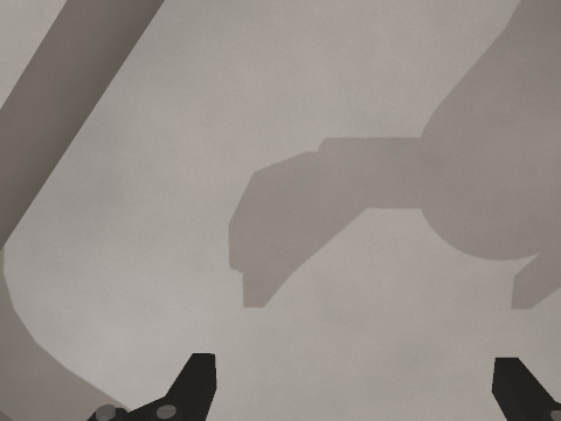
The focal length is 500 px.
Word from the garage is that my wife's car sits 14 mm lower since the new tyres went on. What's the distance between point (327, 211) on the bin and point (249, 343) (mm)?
58
